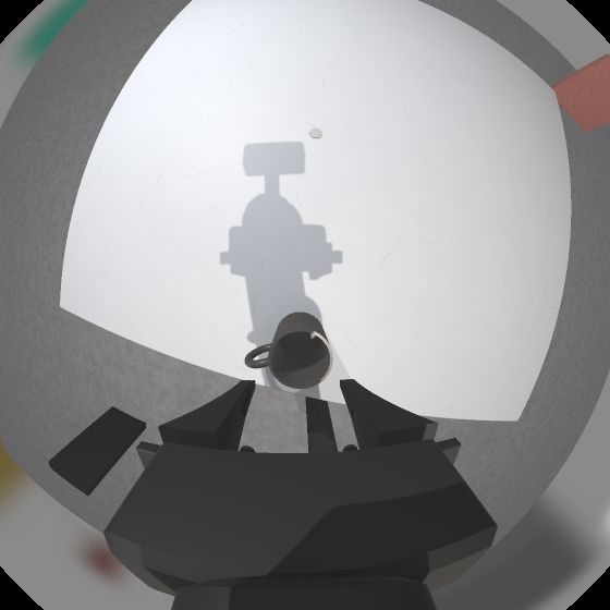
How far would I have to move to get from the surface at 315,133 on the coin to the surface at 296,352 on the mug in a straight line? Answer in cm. 33
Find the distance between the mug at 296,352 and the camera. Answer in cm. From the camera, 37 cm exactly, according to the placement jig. 37
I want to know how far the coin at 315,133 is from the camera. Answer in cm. 32
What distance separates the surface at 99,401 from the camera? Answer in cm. 136
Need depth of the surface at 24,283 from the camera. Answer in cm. 120
